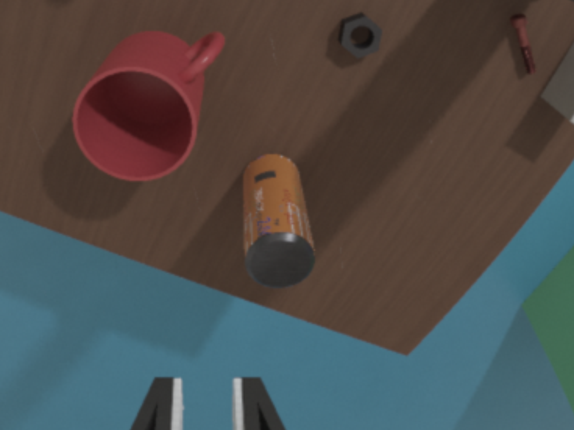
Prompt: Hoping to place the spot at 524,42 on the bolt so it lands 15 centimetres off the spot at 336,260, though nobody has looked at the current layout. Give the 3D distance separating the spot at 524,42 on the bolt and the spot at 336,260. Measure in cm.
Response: 29.5

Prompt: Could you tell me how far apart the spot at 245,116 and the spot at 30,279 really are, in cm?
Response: 124.3

